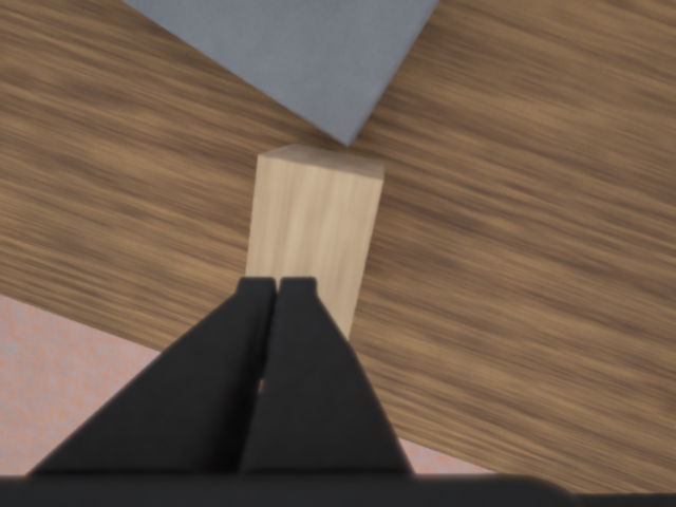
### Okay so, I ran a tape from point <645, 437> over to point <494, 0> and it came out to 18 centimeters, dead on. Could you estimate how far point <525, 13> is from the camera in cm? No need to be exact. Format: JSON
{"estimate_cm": 12}

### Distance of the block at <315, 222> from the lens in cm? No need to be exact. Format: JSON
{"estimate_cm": 11}

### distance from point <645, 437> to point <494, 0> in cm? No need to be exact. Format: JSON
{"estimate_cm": 18}

